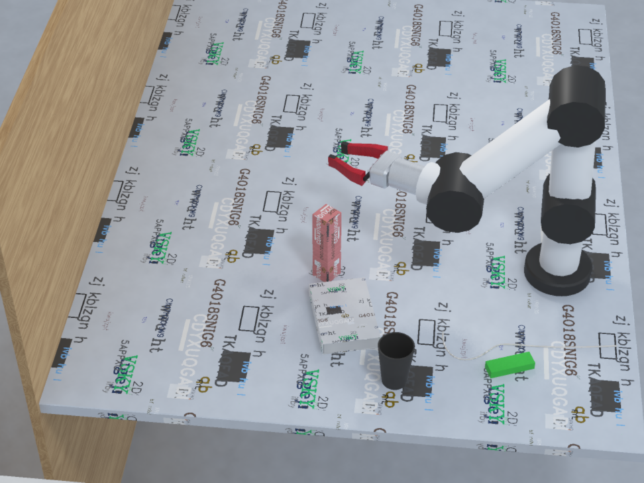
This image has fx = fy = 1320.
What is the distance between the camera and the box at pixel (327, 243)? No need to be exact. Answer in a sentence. The distance from the camera to the box at pixel (327, 243) is 2.8 metres.
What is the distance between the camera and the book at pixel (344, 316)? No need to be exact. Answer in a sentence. The depth of the book at pixel (344, 316) is 2.7 metres.
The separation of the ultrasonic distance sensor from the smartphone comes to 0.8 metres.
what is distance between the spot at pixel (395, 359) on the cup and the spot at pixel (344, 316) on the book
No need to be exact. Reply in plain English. Straight-line distance, the spot at pixel (395, 359) on the cup to the spot at pixel (344, 316) on the book: 0.2 metres.
